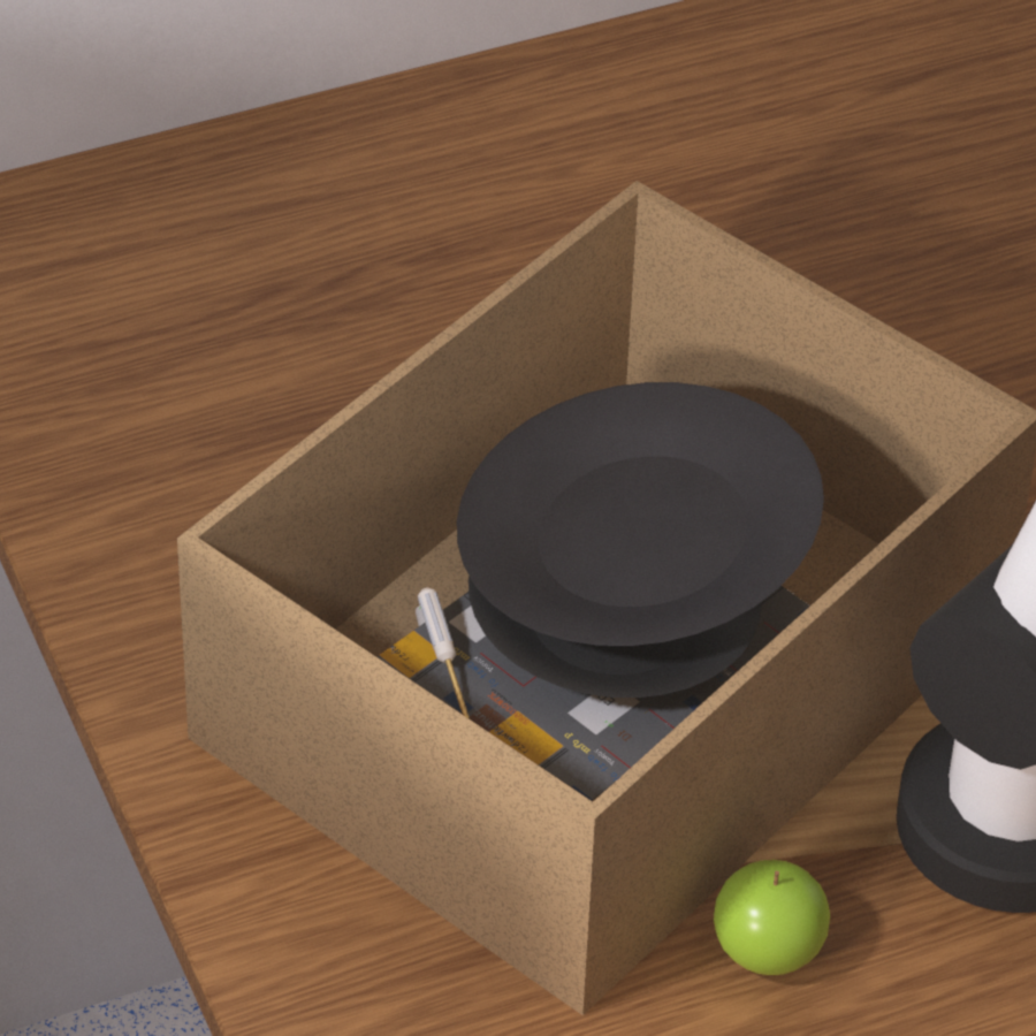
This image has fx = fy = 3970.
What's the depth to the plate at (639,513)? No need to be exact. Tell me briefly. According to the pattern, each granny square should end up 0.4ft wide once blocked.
Looks like 8ft.
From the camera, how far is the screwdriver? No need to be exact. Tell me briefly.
7ft.
